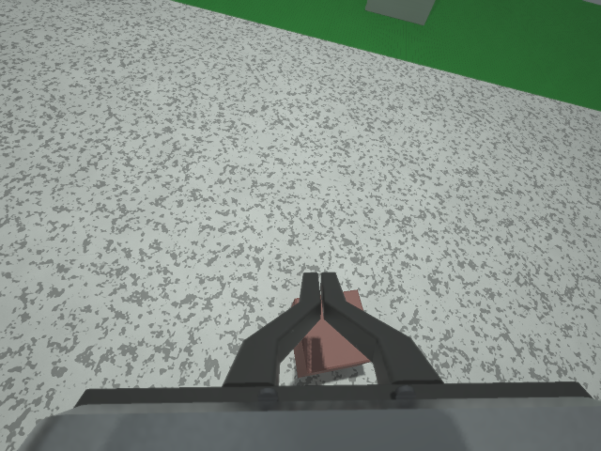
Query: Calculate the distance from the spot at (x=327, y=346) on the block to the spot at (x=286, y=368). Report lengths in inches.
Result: 2.2in
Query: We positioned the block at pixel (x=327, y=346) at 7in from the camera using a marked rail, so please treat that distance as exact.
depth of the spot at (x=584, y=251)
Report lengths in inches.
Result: 12.2in
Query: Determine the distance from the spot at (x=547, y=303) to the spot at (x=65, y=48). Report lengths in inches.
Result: 25.1in
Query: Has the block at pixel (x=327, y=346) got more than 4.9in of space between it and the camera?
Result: yes
